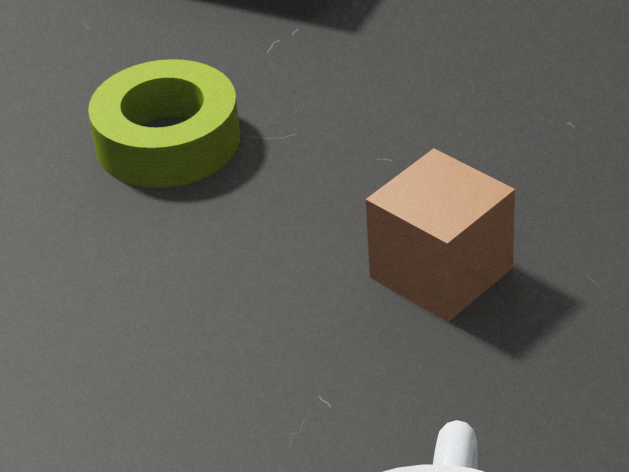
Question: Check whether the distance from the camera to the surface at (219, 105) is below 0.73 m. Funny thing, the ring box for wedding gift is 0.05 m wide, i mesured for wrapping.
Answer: Yes

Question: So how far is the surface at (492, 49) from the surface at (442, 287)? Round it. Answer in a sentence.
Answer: That's roughly 0.16 m.

